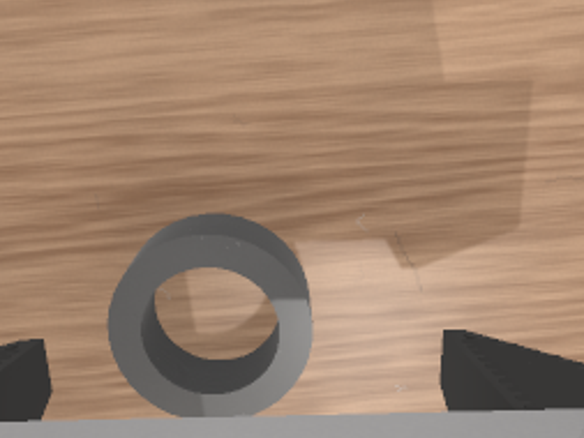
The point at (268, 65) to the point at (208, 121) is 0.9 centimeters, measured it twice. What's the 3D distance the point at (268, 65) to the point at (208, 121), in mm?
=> 9
